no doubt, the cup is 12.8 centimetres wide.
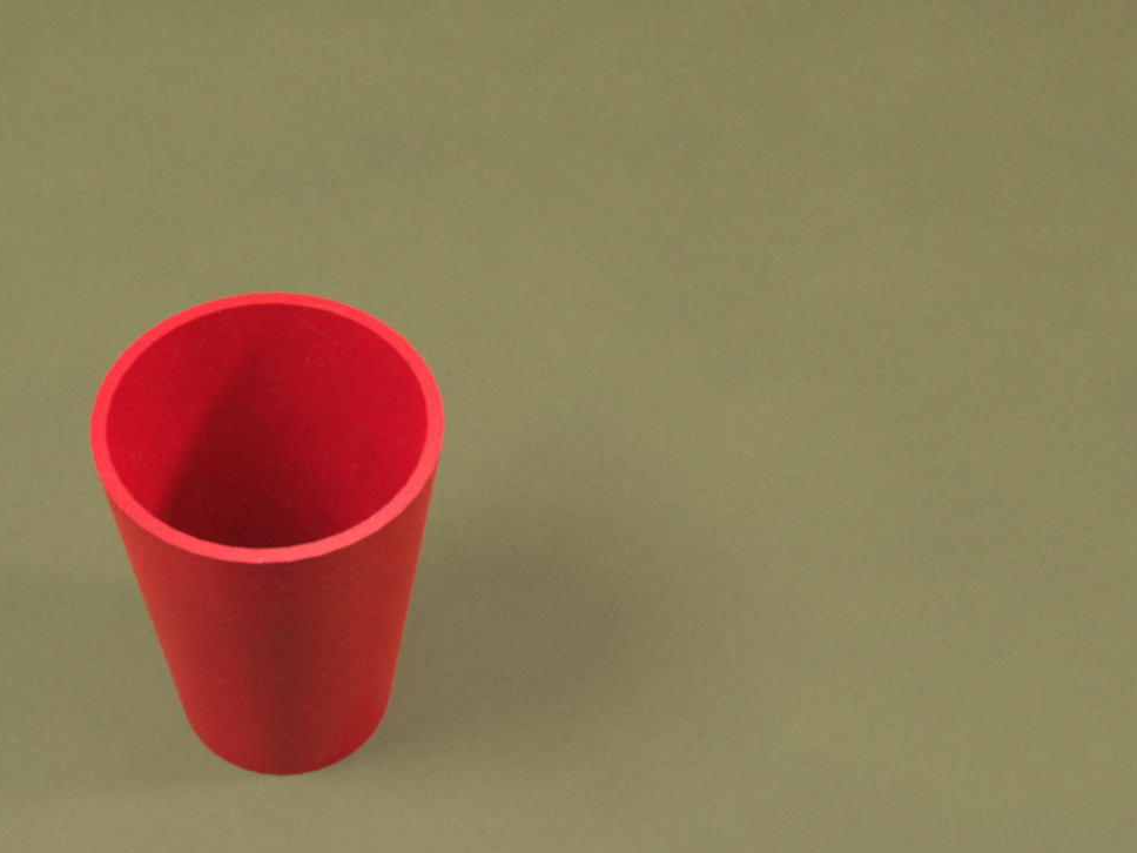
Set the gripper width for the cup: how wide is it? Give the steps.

True size ≈ 12.8 cm (from the question)
So the width is 12.8 cm.
